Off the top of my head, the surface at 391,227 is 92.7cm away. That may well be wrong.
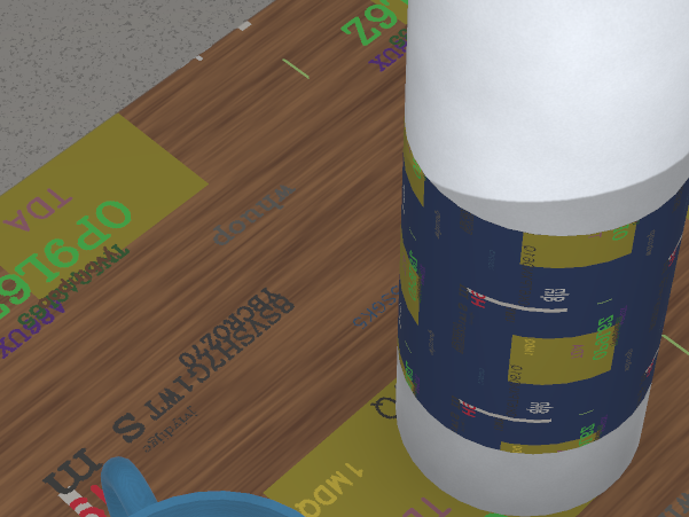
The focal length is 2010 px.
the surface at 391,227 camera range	76.7cm
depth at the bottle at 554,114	52.7cm
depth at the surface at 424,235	60.1cm
